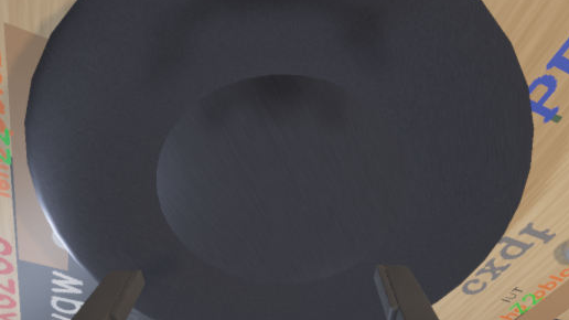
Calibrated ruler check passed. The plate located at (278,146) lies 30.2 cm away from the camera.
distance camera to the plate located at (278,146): 30.2 cm
